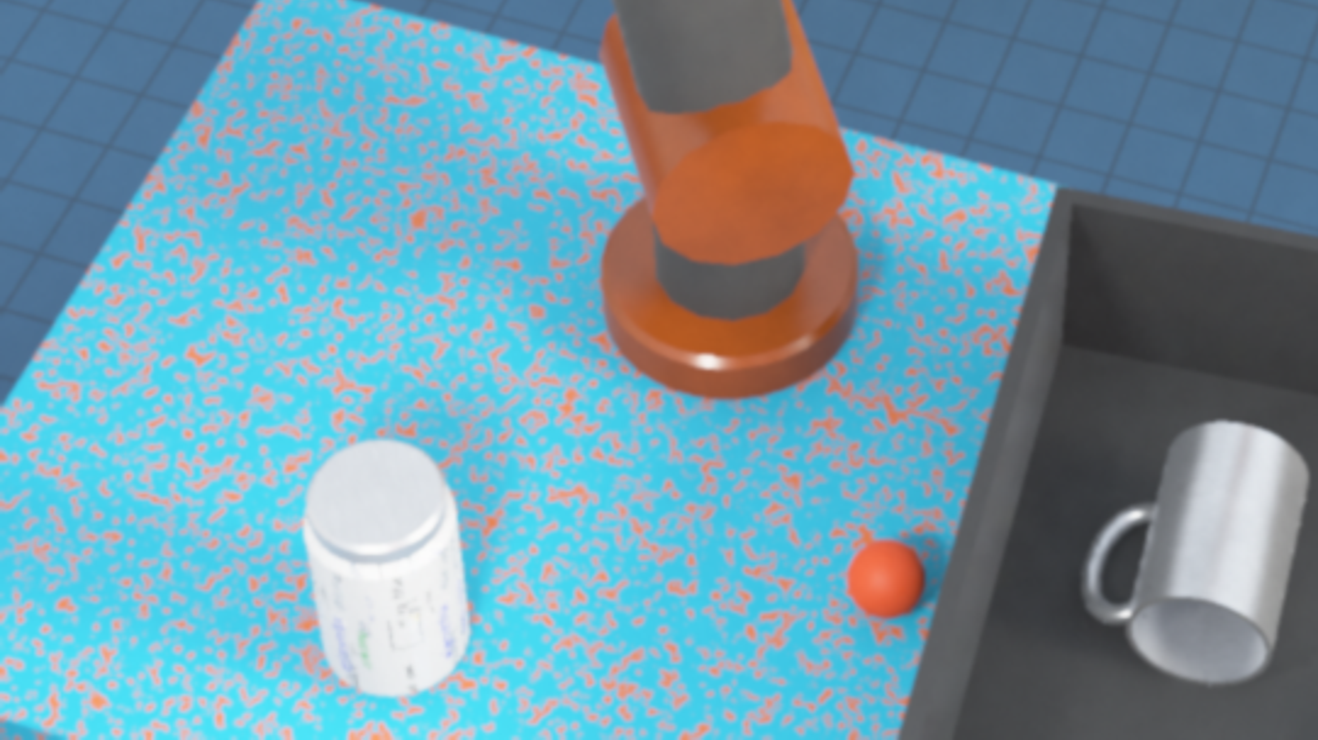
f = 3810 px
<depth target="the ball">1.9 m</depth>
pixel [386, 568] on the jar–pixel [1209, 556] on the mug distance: 0.4 m
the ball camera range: 1.9 m
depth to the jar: 1.81 m
